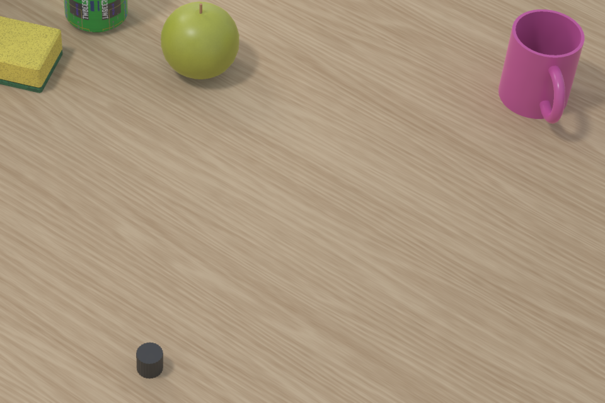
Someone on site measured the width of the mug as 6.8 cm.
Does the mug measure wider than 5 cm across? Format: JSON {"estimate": true}
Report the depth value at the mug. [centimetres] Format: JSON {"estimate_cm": 143}
